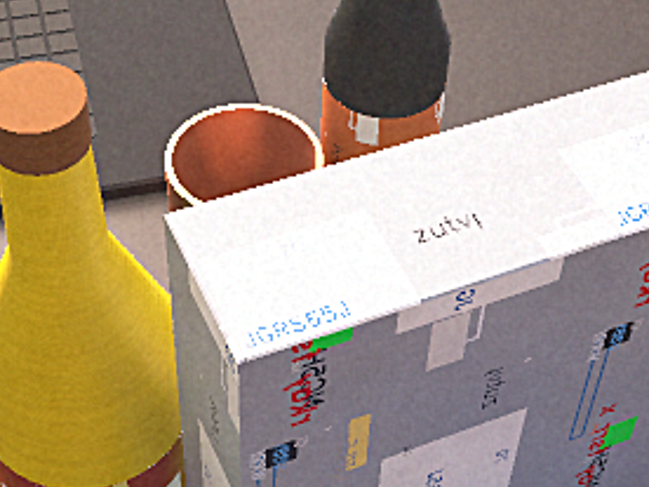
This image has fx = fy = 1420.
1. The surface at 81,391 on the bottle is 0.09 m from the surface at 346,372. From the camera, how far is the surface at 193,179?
0.627 m.
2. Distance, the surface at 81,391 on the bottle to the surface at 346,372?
0.09 m, going by the figure you gave.
